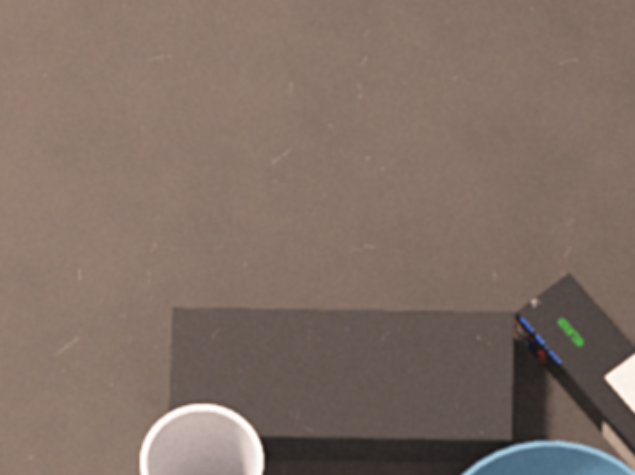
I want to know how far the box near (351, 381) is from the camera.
around 427cm
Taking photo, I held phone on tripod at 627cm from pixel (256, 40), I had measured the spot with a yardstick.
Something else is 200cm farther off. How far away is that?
827cm
